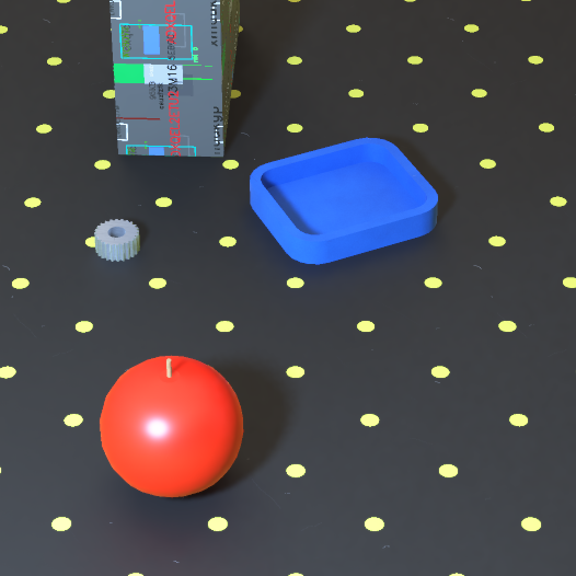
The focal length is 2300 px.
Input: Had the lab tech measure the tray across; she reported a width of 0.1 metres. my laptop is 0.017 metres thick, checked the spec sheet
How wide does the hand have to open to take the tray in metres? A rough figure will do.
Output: 0.1 metres
